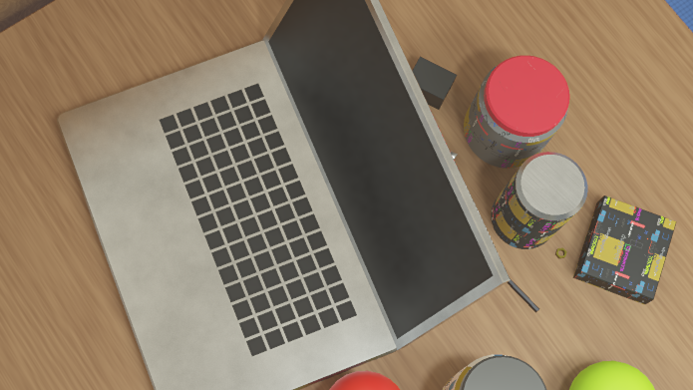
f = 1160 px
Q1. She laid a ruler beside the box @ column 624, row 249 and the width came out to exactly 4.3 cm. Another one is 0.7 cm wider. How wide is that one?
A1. 5 cm

